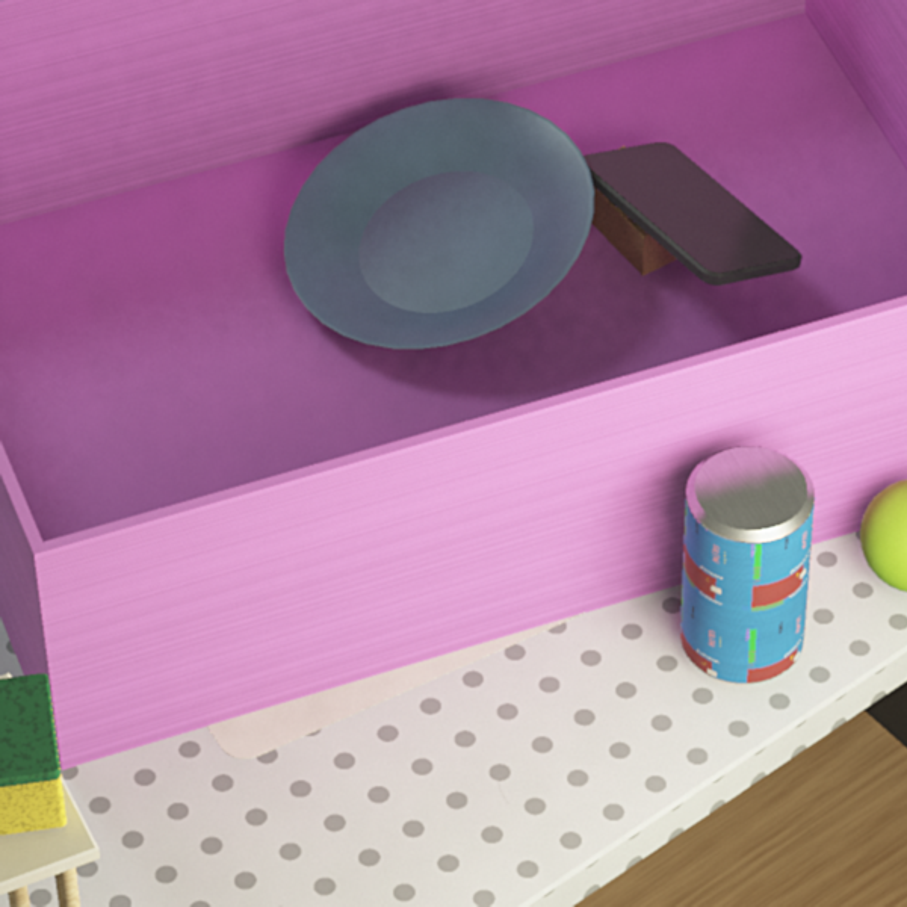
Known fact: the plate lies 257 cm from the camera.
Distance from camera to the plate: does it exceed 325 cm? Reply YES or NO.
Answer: NO.
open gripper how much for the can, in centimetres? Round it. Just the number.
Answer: 7
